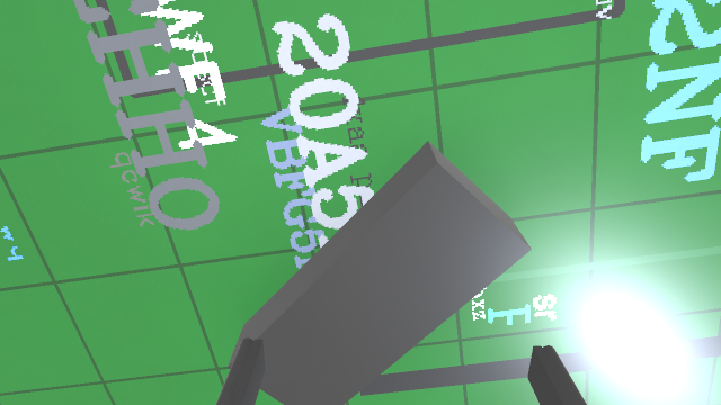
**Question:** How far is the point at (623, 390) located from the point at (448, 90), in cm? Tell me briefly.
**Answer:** That's roughly 14.1 cm.

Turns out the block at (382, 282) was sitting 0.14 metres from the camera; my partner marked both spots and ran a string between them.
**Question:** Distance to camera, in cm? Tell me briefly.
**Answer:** The stated value is 14 cm.

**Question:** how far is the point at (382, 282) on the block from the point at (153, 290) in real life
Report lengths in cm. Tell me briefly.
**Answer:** Straight line: 8.7 cm.

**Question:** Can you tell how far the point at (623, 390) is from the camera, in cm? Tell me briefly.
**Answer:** The depth is 18.3 cm.

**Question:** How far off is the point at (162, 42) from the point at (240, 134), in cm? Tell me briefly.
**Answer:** Straight line: 3.4 cm.

